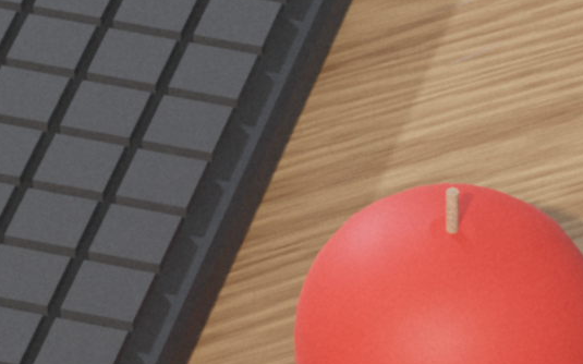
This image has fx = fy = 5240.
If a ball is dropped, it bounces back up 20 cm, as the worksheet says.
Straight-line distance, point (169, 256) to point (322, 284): 6.7 cm.
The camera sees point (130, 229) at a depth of 113 cm.
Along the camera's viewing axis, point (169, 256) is 112.8 cm out.
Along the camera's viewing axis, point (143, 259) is 112.2 cm out.
